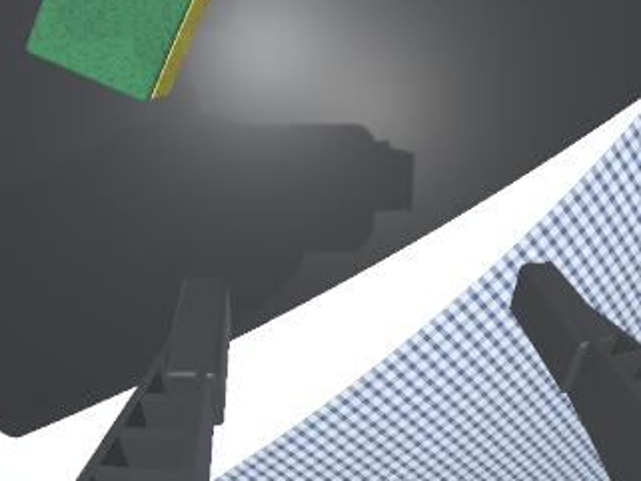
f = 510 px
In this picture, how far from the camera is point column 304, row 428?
49.3 in.
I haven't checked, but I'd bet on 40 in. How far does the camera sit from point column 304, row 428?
49.3 in.
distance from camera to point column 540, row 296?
4.3 in.
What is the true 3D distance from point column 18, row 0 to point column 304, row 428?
47.9 in.
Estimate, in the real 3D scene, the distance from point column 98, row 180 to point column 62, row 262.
2.1 in.
